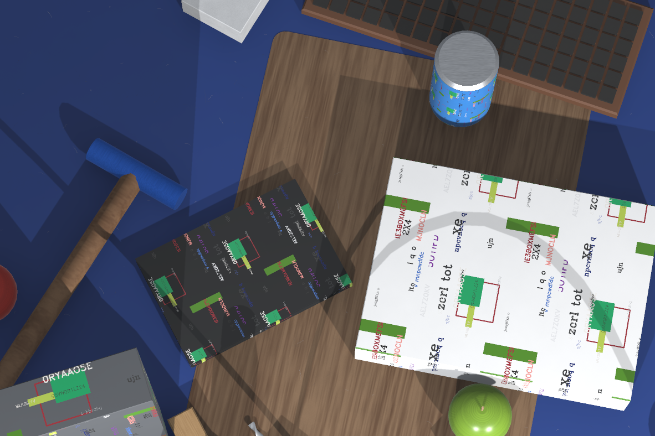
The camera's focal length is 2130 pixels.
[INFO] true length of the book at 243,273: 0.6 feet
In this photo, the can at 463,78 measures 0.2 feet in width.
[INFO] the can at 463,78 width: 0.2 feet
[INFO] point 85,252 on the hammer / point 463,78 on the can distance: 1.3 feet
